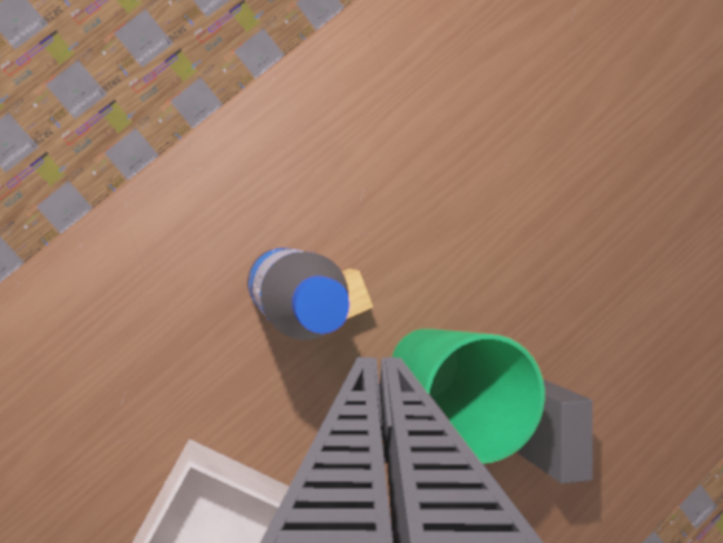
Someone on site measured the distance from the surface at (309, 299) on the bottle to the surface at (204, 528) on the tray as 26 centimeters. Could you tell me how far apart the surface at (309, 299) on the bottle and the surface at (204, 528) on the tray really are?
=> 26 centimeters
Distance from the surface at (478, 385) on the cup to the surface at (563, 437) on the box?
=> 7.3 centimeters
